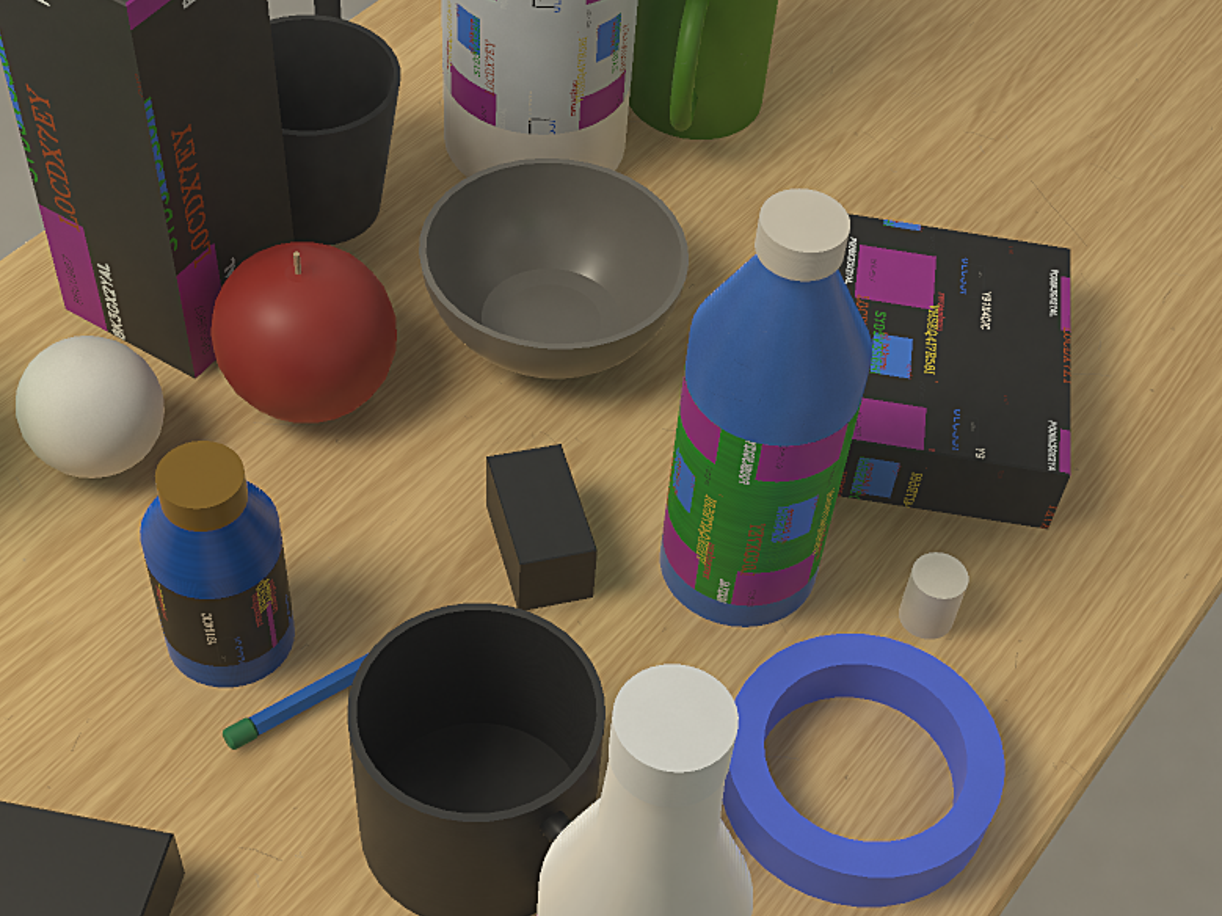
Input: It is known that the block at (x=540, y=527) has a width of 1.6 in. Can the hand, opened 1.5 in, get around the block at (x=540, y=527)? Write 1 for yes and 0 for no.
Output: 0
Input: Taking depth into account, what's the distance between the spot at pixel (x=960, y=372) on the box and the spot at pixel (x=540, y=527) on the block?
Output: 8.9 in
